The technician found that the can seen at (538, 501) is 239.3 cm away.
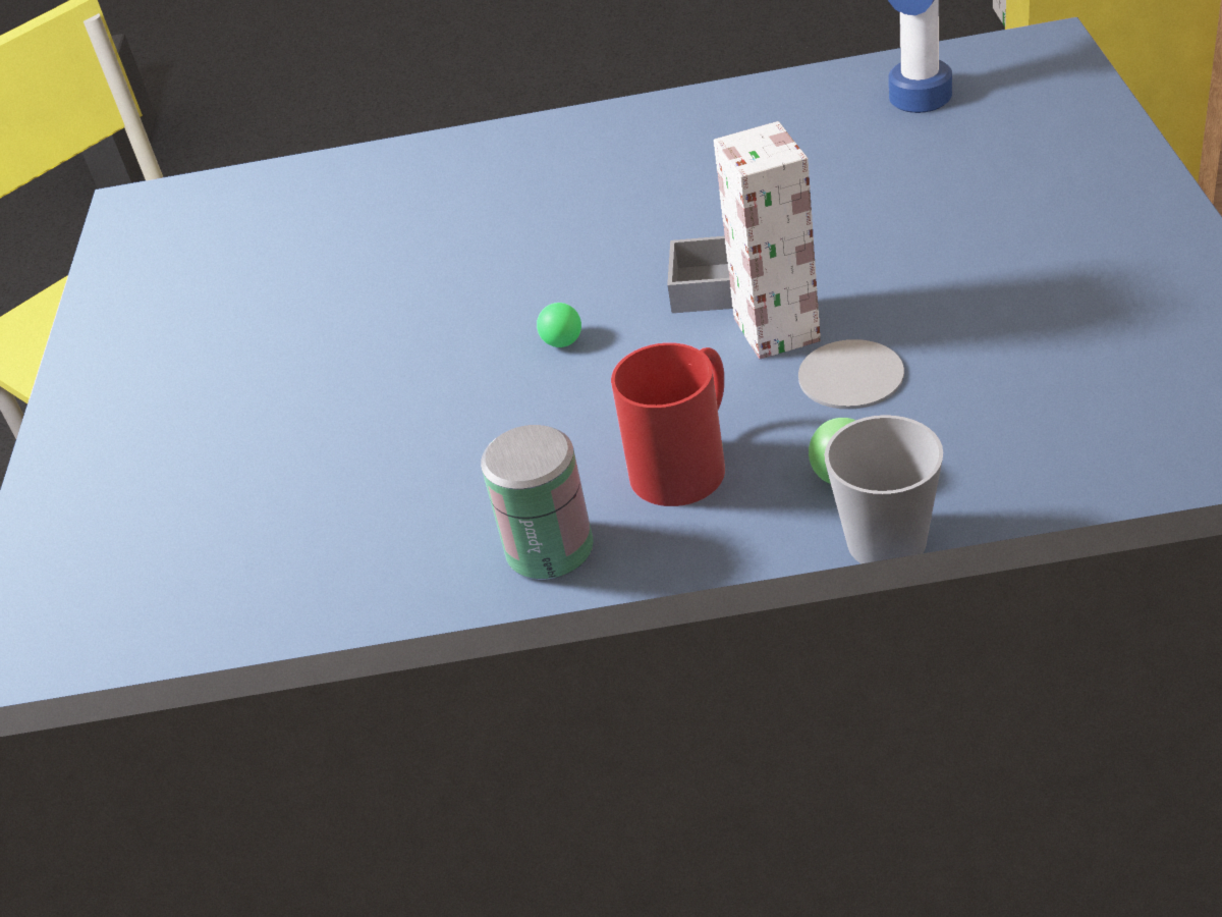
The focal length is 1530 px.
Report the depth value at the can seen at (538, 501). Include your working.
Distance ≈ 239.3 cm (as stated)
So the depth is 239.3 cm.
